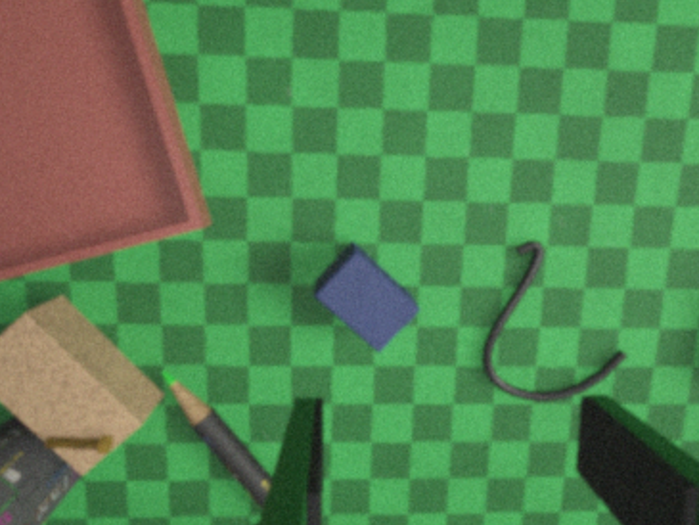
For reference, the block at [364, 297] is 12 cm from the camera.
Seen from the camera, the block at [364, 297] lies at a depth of 12 cm.
